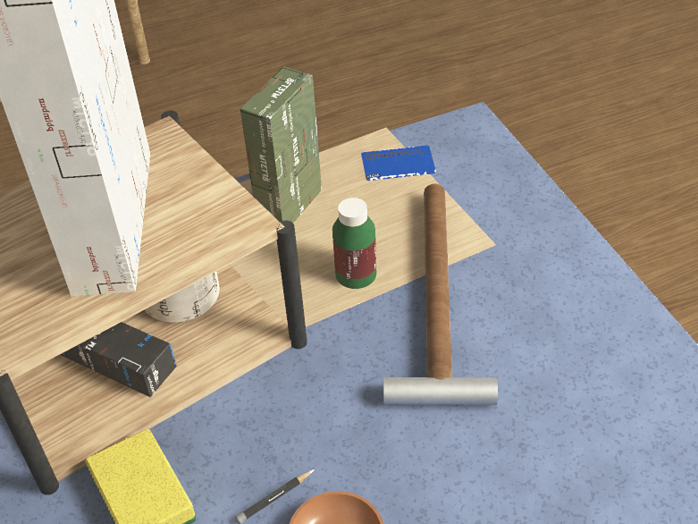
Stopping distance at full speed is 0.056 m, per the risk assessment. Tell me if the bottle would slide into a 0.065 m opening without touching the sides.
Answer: Yes.
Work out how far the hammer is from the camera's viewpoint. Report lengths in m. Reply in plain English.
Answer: 1.036 m.
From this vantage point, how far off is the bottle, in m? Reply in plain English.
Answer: About 1.064 m.
